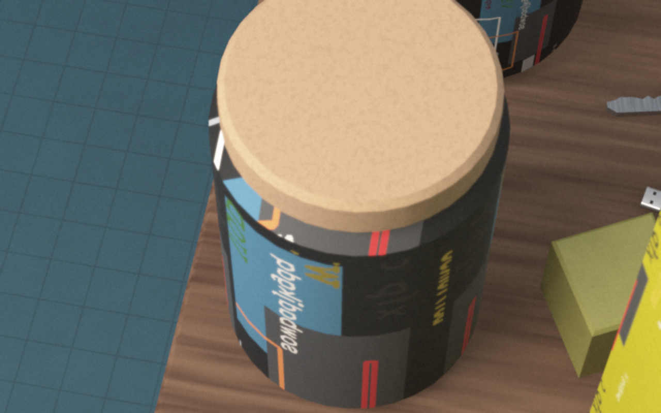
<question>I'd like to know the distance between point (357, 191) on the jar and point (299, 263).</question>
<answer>I get 3.5cm.</answer>
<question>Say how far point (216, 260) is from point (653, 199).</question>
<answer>14.8cm or so.</answer>
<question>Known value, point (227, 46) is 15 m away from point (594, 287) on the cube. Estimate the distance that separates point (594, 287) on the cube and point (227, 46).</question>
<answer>I think there's been a mix-up: it looks like 14.7cm, not 15 m.</answer>
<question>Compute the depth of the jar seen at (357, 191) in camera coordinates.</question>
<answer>I'd say 44.6cm.</answer>
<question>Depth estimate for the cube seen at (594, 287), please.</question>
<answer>Somewhere near 54.1cm.</answer>
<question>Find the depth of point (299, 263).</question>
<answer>Its depth is about 47.1cm.</answer>
